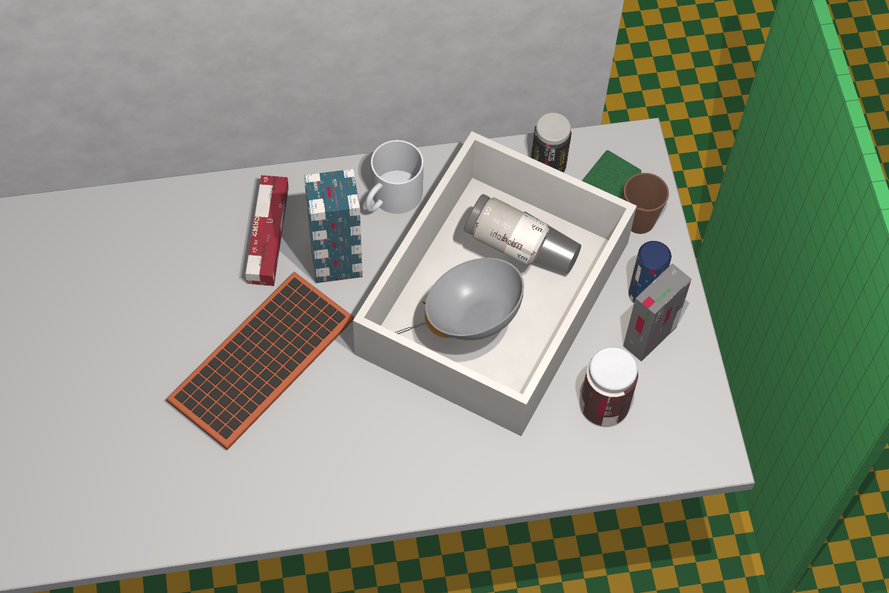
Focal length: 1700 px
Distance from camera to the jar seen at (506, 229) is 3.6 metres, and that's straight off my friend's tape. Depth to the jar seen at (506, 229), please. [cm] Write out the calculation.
Depth = 360.0 cm (as stated)
Answer: 360.0 cm
